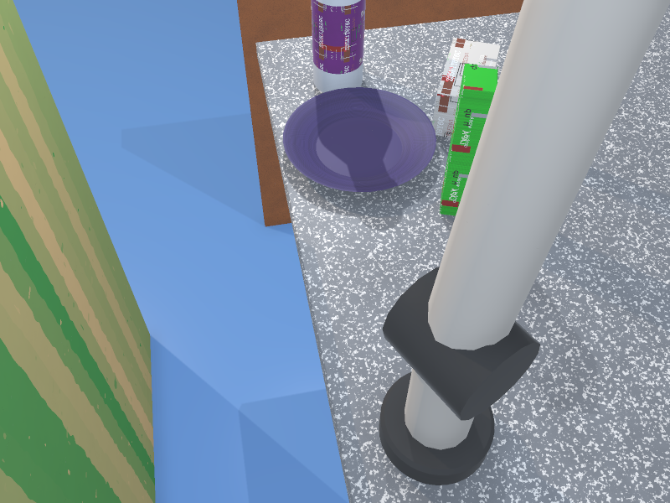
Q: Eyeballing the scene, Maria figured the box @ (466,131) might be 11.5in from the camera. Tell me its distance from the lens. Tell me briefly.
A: Roughly 30.1in from the viewpoint.
